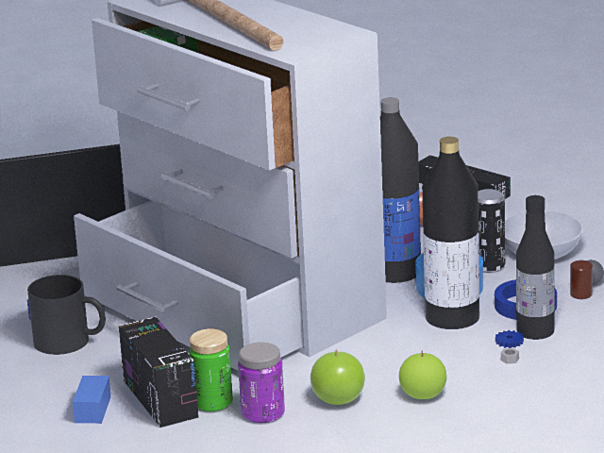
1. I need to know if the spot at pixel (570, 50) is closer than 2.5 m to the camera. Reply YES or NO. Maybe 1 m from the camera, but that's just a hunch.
NO.
